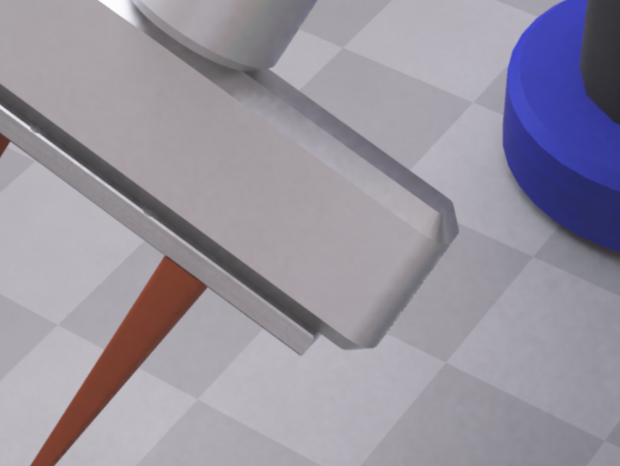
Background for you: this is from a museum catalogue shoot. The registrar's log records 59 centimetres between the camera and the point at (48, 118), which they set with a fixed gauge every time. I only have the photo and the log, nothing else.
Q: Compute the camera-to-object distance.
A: 59 centimetres
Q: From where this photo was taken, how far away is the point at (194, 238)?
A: Approximately 59 centimetres
